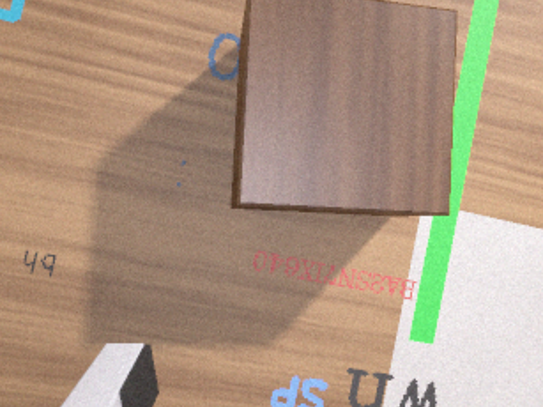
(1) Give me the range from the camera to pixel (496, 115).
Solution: In camera coordinates, pixel (496, 115) has a depth of 191 millimetres.
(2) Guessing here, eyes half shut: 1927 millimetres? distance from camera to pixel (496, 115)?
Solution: The camera is separated from pixel (496, 115) by 191 millimetres.
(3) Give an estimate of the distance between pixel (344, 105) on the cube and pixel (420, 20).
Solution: Going straight from pixel (344, 105) on the cube to pixel (420, 20) covers 27 millimetres.
